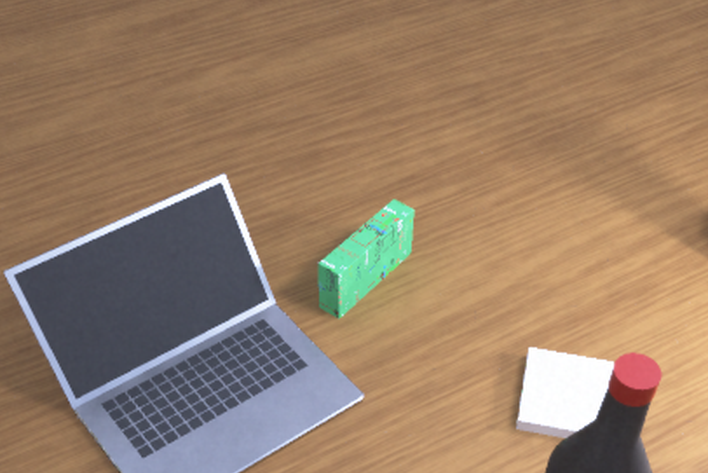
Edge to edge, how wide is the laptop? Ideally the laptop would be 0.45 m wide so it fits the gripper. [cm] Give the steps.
Distance ≈ 140.5 cm
Edges: (69, 404), (267, 285)
Apparent span = √((267 − 69)² + (404 − 285)²) = 231 px
Focal length ≈ 1000 px
Physical span = distance × apparent span / focal length = 140.5 × 231 / 1000 = 32.5 cm
